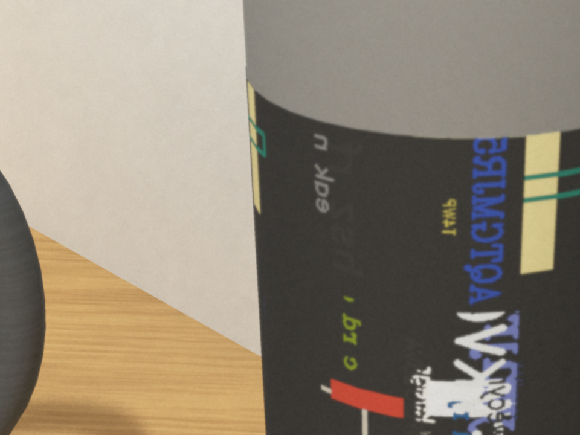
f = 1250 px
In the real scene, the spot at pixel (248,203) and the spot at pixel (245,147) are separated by 14mm, point to point.
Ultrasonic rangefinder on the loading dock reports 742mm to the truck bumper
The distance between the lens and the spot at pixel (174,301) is 332mm.
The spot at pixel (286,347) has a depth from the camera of 184mm.
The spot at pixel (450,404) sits 171mm from the camera.
